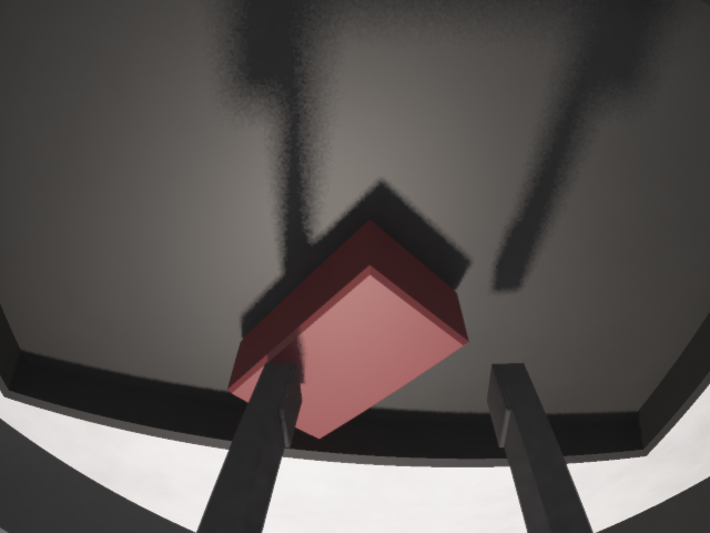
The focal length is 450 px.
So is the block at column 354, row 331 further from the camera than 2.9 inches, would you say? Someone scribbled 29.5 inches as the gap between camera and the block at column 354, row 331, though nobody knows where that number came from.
Yes.
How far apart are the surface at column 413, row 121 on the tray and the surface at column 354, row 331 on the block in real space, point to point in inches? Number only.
2.1
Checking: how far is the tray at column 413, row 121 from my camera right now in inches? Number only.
4.1
